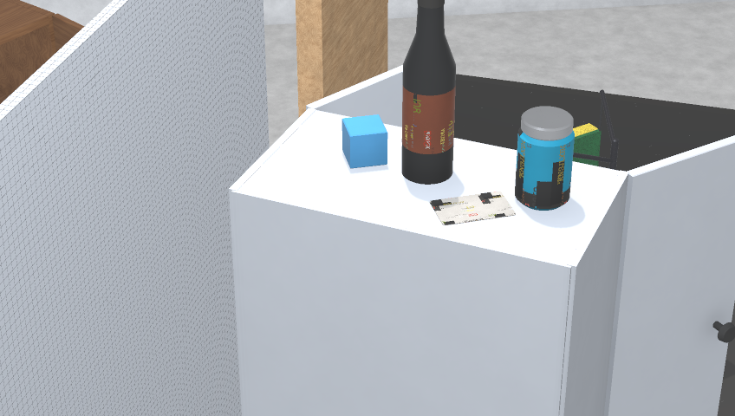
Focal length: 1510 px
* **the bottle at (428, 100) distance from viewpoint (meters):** 1.7
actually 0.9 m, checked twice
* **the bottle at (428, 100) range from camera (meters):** 0.9
